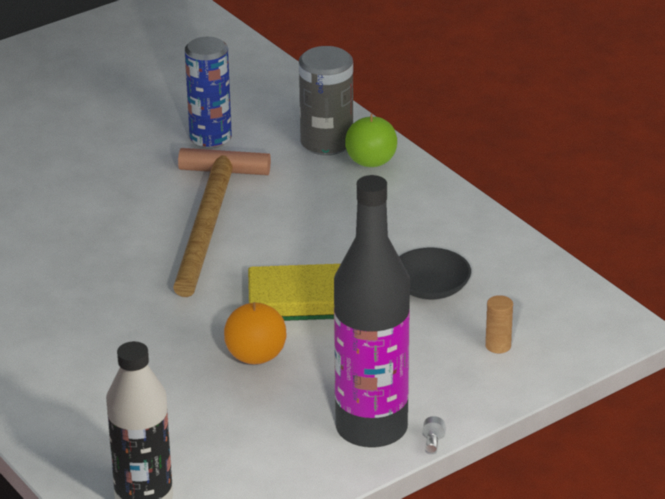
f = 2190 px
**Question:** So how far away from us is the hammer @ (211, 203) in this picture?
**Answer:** It's 2.58 m away.

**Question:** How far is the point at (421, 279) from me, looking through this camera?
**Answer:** About 2.49 m from the camera.

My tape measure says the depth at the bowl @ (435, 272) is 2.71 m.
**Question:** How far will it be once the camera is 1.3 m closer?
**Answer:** That comes to 1.41 m.

